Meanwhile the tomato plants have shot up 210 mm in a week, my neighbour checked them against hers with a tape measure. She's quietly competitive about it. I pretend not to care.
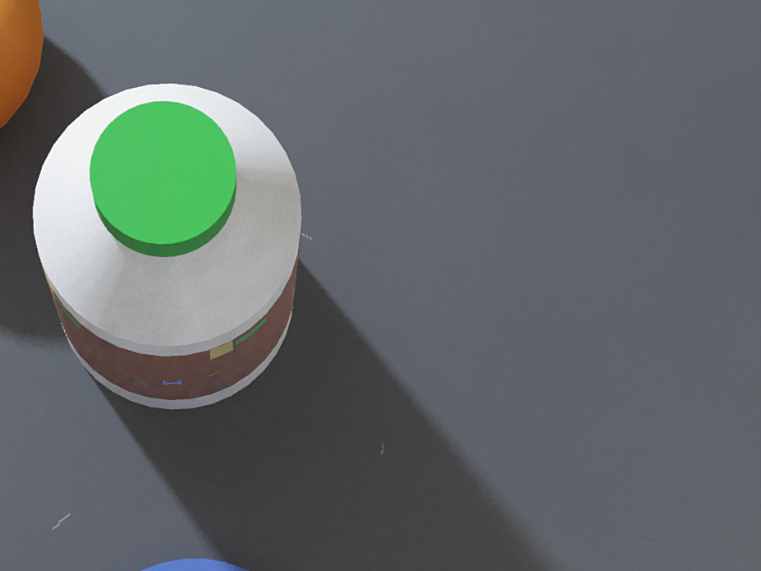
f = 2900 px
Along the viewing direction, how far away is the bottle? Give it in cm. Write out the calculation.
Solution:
Real span ≈ 5.6 cm
Edges: (37, 246), (299, 246)
Span in pixels = 299 - 37 = 262 px
Depth = focal length * real span / span in pixels = 2900 * 5.6 / 262 = 62.0 cm
